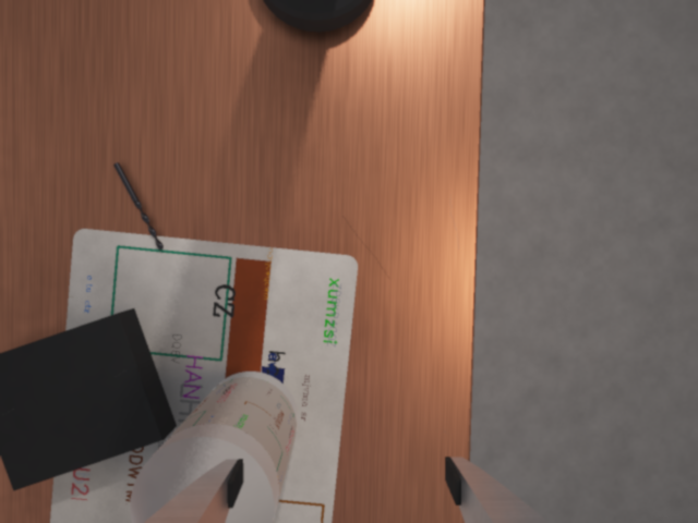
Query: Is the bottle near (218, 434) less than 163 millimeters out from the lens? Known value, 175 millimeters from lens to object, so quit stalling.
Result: no
